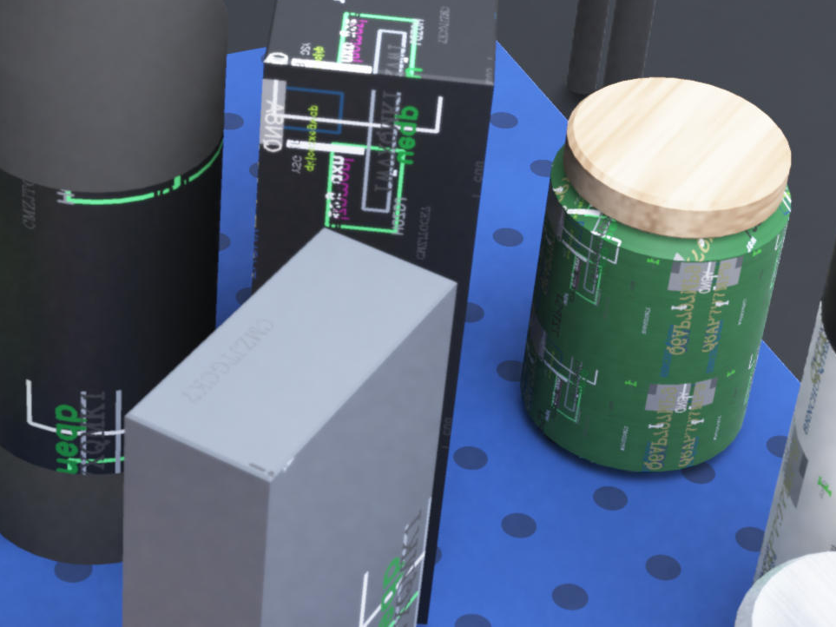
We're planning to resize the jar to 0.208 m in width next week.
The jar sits 0.782 m from the camera.
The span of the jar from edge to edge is 0.08 m.
